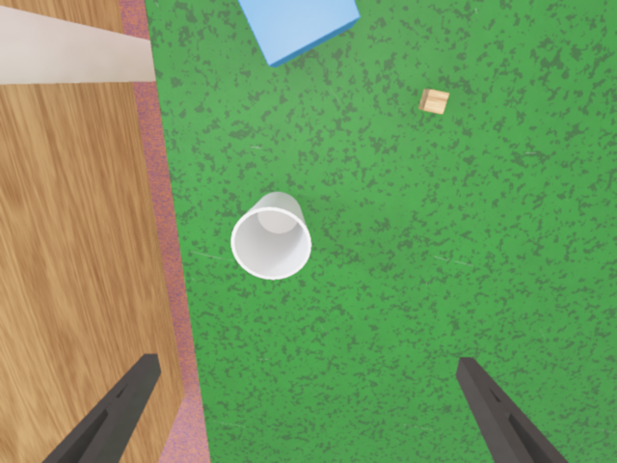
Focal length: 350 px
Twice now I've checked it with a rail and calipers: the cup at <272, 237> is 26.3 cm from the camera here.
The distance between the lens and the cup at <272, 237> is 26.3 cm.
